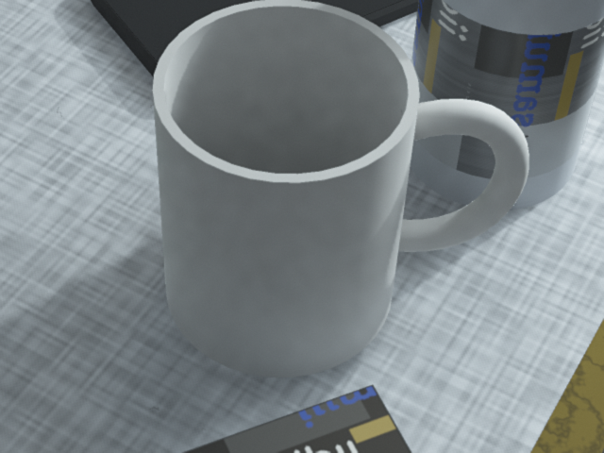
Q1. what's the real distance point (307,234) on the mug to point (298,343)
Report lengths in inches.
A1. 1.9

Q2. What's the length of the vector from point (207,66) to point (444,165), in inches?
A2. 3.8

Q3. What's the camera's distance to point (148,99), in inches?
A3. 19

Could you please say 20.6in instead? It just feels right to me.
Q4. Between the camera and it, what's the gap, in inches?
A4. 19

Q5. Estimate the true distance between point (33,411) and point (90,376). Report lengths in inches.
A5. 0.8

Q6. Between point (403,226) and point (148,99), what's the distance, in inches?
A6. 4.7

